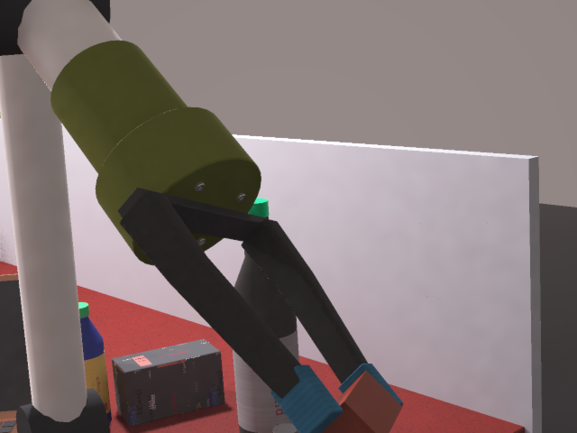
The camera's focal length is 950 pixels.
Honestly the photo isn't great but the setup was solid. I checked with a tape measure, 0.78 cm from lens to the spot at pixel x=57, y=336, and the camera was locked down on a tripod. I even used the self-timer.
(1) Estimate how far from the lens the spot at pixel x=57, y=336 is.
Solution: That 0.78 cm doesn't fit this picture. I'd estimate 0.78 meters.
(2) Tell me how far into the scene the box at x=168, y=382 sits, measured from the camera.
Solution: About 1.23 meters.
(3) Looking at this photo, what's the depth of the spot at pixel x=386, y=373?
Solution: About 1.3 meters.
